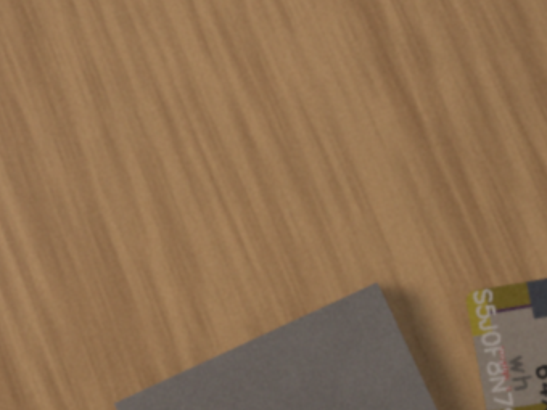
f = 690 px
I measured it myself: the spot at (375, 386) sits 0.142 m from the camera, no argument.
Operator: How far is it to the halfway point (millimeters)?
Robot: It works out to 71 millimeters.
